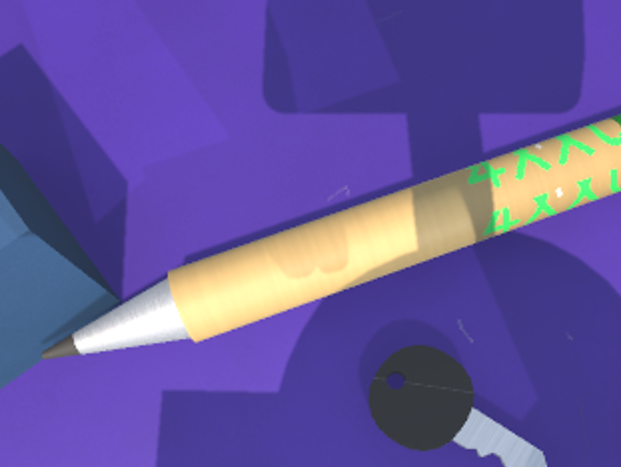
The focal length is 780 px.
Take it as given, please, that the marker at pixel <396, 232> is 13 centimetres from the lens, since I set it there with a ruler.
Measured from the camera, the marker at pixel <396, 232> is 13 centimetres away.
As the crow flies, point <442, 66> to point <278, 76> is 3 centimetres.
